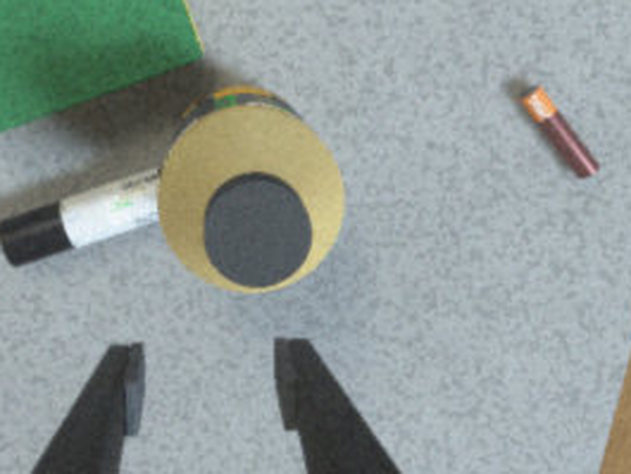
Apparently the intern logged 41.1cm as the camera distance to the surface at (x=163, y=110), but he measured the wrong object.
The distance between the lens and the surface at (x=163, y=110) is 32.3cm.
